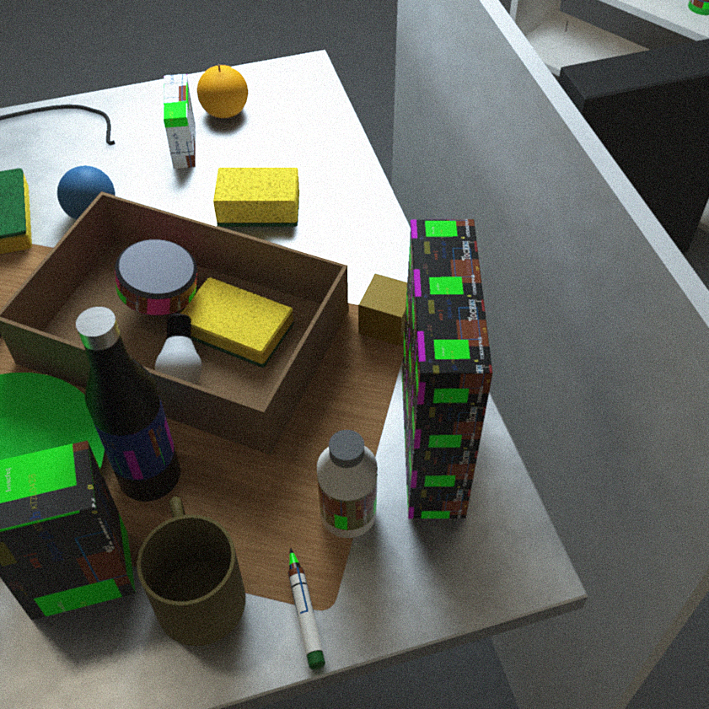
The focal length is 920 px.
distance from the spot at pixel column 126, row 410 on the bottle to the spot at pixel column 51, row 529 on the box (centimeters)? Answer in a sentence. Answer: My estimate is 11.4 cm.
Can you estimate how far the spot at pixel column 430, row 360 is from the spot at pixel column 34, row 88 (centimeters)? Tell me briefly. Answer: Roughly 233.3 cm.
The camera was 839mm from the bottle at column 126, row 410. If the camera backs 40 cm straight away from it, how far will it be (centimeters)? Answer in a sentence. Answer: That comes to 123.9 cm.
